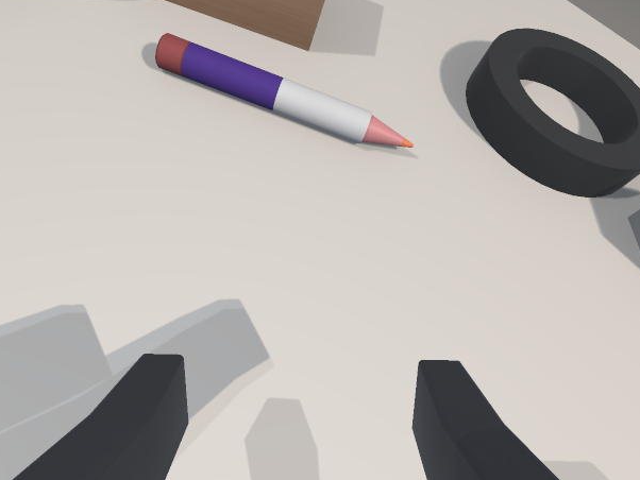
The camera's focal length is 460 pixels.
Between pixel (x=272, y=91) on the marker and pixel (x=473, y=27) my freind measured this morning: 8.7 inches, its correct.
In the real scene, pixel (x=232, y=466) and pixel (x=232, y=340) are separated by 1.9 inches, point to point.
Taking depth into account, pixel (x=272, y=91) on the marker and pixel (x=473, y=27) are 8.7 inches apart.
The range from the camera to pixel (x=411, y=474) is 7.2 inches.
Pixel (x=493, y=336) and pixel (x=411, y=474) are 3.2 inches apart.
